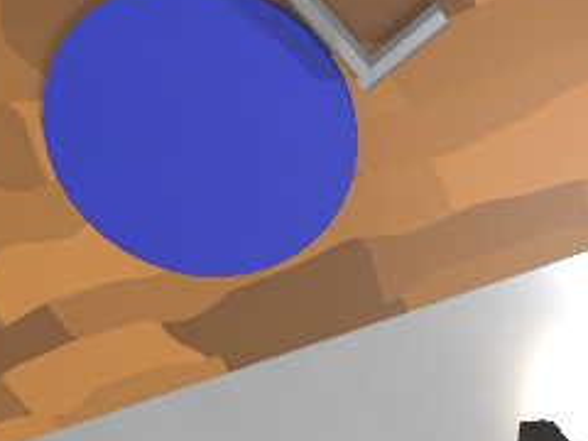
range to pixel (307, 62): 7.4 inches
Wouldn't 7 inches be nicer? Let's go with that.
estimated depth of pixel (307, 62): 7.4 inches
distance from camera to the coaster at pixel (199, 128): 7.9 inches
